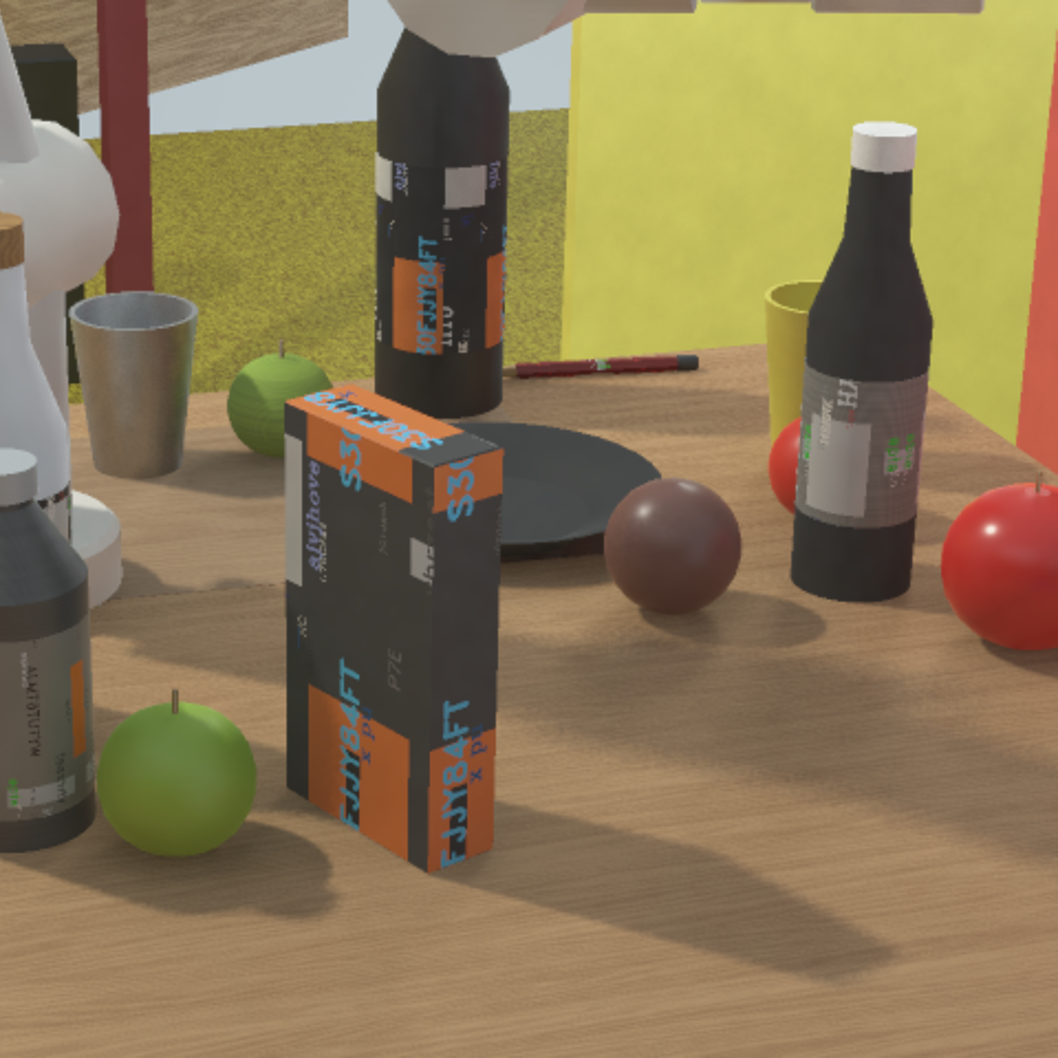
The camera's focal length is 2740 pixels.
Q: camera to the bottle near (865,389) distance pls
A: Close to 131.4 cm.
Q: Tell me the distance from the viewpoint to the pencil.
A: Somewhere near 167.1 cm.
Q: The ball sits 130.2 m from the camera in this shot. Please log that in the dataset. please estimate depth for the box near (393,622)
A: 108 cm or so.
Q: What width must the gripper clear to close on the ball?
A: It's about 6.5 cm across.
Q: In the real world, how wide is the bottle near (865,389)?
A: Approximately 5.9 cm.
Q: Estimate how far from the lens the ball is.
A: That 130.2 m doesn't fit this picture. I'd estimate 130.2 cm.
